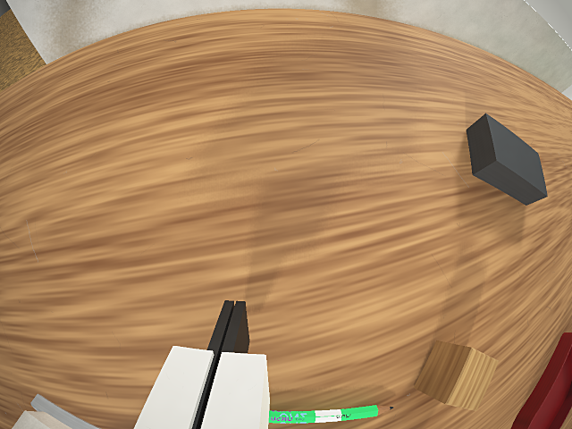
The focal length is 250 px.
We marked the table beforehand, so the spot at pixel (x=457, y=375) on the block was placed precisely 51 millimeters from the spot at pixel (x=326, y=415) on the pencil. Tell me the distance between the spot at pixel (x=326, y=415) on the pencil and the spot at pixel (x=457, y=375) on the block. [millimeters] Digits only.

51

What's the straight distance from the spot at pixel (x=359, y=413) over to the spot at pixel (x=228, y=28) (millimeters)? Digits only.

209

